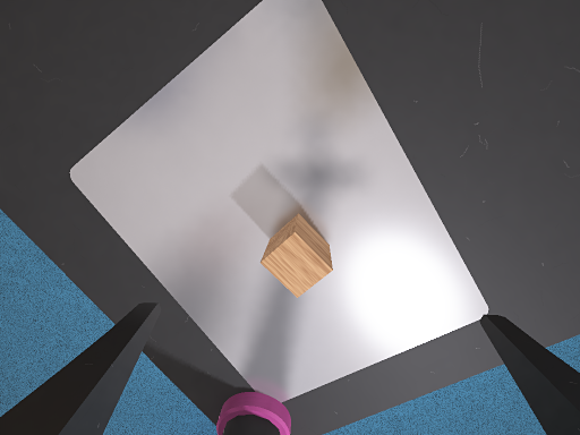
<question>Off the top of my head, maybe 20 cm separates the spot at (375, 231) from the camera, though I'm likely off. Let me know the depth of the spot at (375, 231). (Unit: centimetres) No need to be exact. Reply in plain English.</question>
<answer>It's roughly 25 cm from the lens.</answer>
